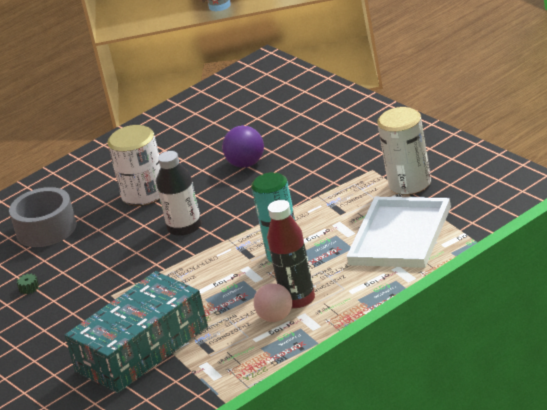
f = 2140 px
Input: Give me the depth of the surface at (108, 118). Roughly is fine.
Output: 5.1 m
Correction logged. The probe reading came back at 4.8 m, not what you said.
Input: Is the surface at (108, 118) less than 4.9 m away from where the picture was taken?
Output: yes
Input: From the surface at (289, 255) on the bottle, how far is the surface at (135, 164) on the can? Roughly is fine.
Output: 0.4 m
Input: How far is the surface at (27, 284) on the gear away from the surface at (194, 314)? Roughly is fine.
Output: 0.3 m
